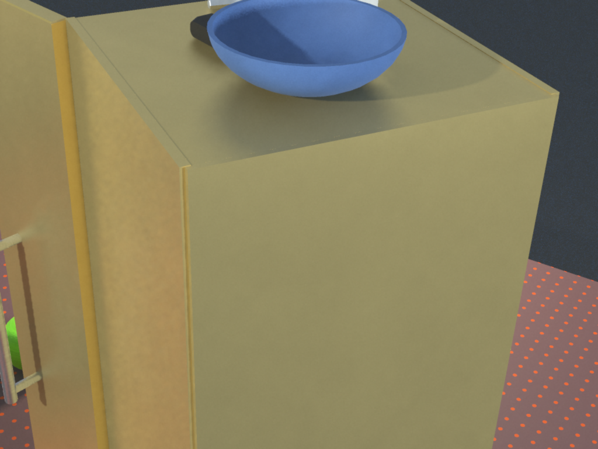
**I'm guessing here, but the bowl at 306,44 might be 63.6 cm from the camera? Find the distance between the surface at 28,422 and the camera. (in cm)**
Around 110.7 cm

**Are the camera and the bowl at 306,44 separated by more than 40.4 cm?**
Yes

